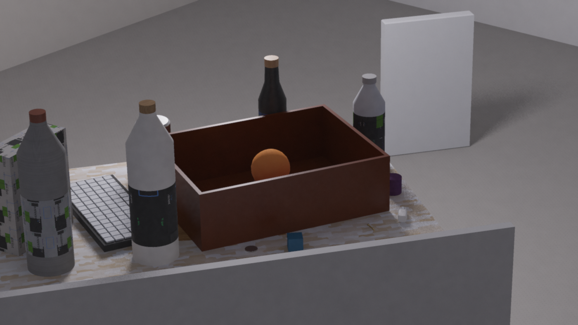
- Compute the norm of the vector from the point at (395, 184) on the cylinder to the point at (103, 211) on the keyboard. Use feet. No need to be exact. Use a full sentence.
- The point at (395, 184) on the cylinder and the point at (103, 211) on the keyboard are 2 feet apart.
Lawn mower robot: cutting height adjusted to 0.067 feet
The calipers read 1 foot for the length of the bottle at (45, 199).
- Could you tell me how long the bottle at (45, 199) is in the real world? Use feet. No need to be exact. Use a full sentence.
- The overall length of the bottle at (45, 199) works out to 1 foot.
